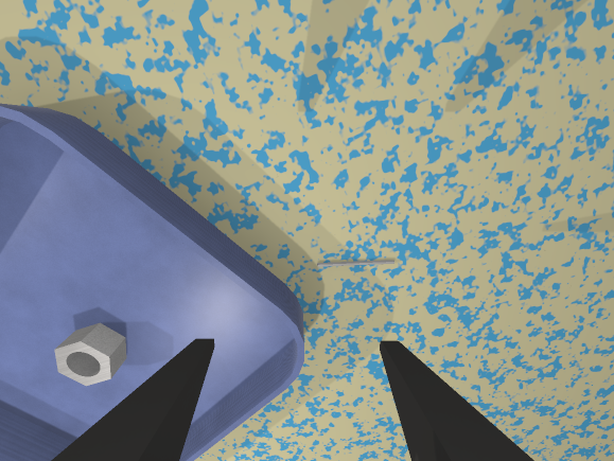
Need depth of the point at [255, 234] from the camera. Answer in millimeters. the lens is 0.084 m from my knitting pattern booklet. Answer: The z-distance from the camera to the point at [255, 234] is 187 millimeters.
